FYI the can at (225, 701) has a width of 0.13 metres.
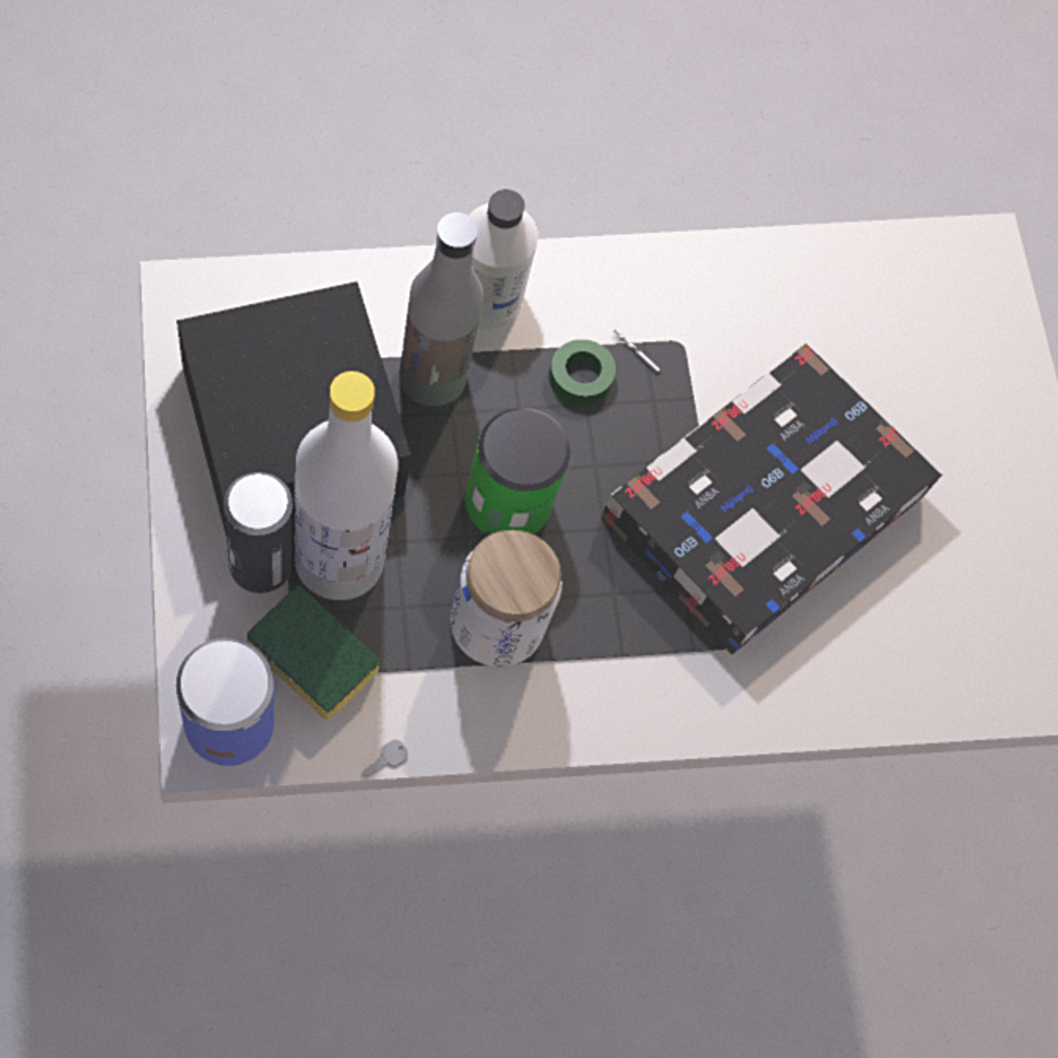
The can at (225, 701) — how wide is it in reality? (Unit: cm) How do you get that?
True size = 13.0 cm (as stated)
No estimate is needed, so the answer is 13.0 cm.
